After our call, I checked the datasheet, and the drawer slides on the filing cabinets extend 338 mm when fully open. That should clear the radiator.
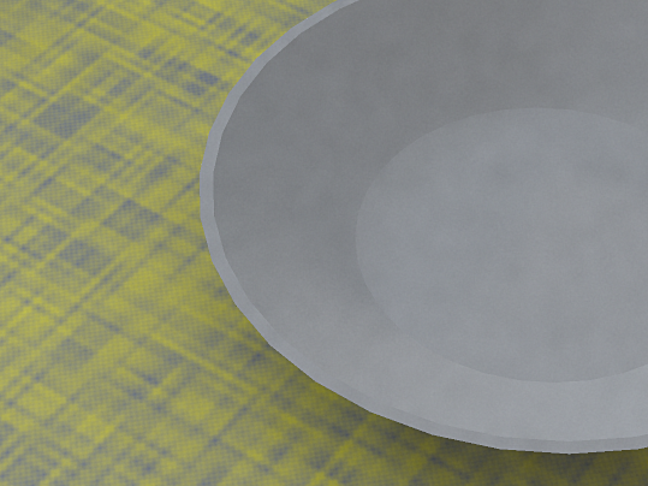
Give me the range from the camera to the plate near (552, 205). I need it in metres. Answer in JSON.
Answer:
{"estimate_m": 0.43}
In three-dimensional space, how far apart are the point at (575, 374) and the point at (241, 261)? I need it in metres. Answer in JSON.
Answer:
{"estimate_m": 0.075}
